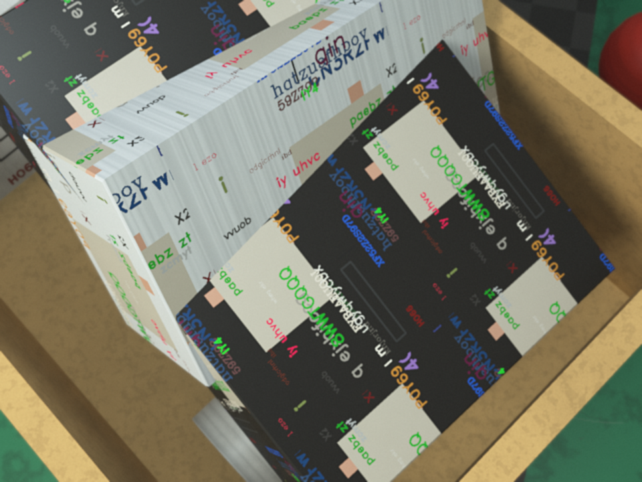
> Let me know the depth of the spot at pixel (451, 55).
0.332 meters
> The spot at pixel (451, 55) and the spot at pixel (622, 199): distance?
0.108 meters
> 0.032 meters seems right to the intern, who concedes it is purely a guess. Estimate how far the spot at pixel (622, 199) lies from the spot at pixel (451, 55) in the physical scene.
0.108 meters
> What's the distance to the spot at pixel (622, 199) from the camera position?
0.374 meters
